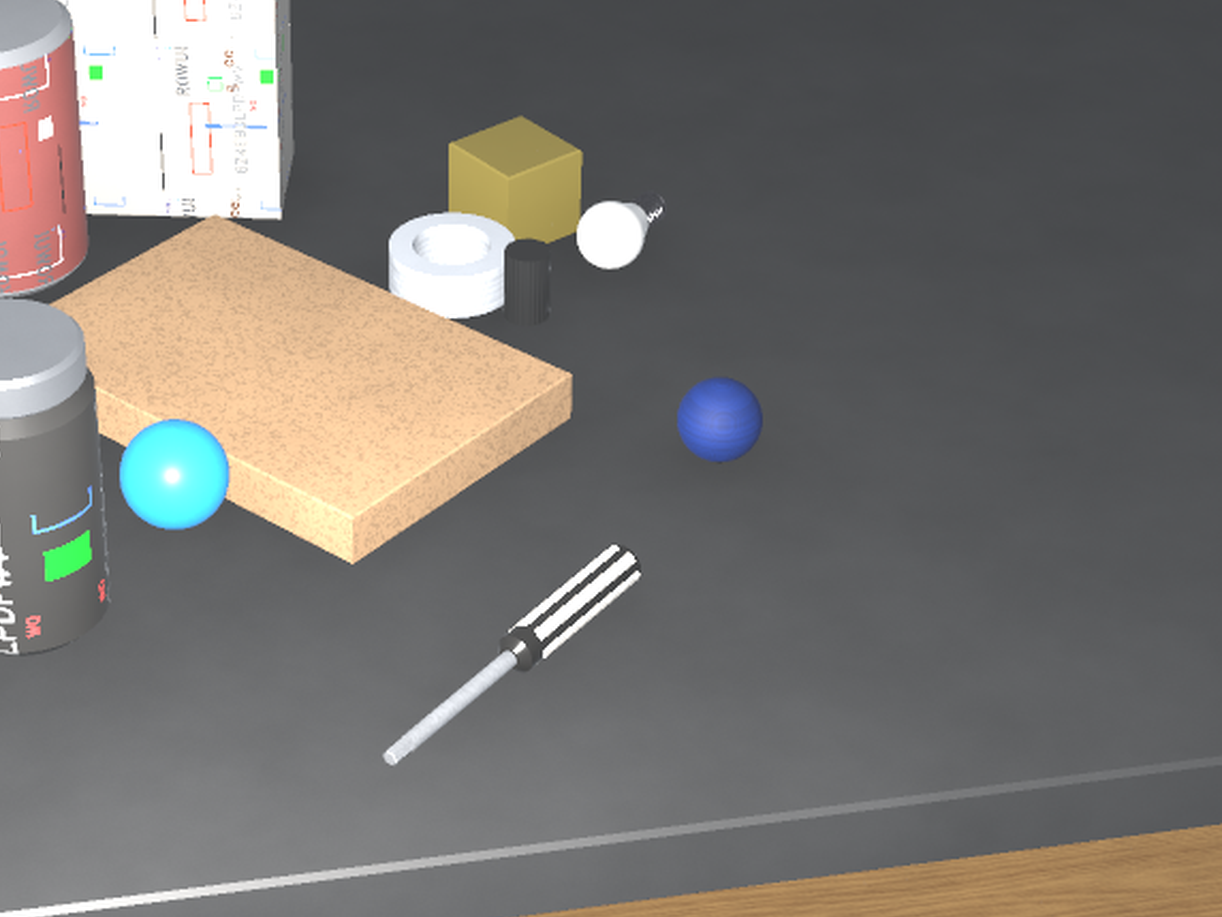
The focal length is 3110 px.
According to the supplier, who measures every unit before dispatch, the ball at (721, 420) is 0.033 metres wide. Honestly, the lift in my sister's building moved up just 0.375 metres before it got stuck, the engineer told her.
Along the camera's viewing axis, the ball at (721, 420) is 1.238 metres out.
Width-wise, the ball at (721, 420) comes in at 0.033 metres.
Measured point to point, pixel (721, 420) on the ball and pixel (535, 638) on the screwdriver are 0.148 metres apart.
